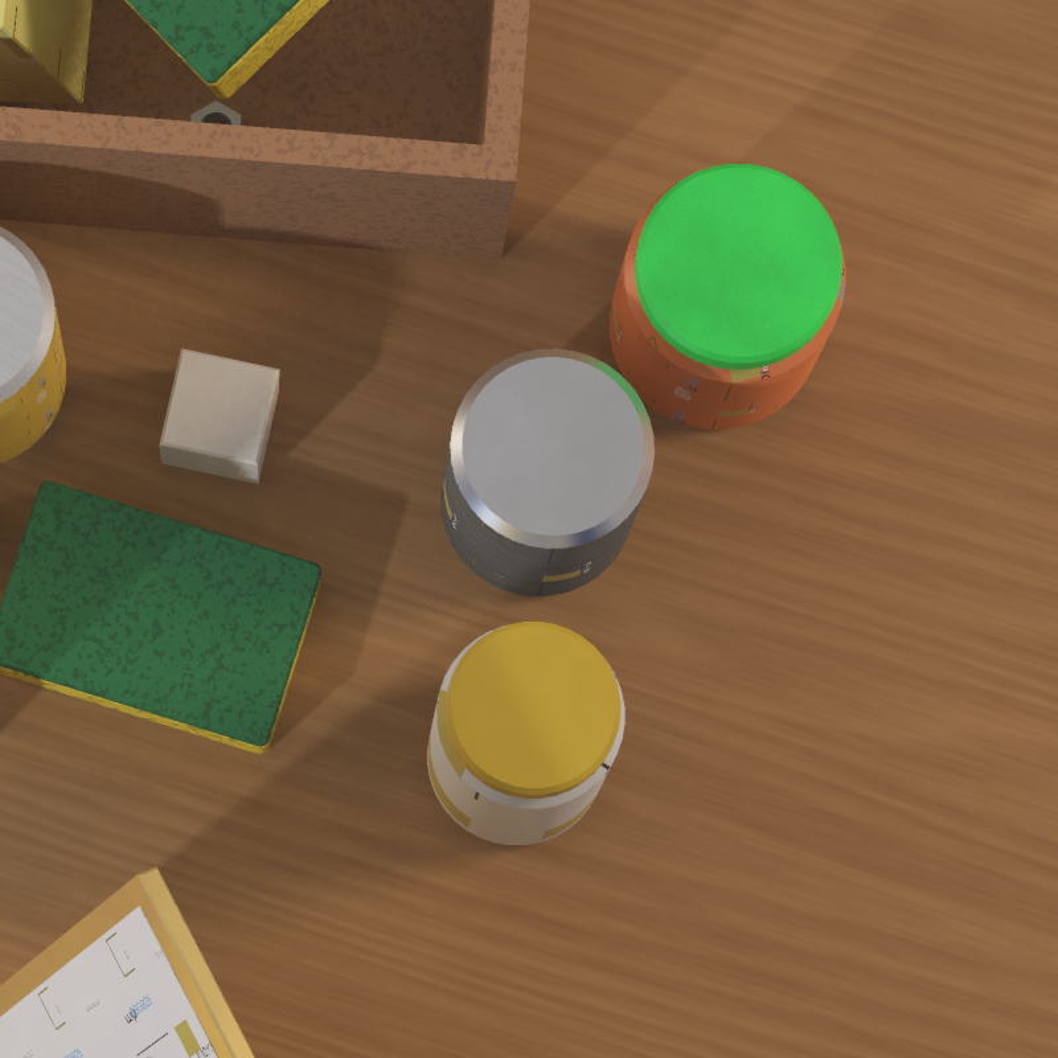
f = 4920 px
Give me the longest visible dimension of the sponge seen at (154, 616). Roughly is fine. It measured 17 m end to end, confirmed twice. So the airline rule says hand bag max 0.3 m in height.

I think there's been a mix-up: it looks like 0.1 m, not 17 m.

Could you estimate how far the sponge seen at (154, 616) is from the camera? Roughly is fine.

about 1.9 m

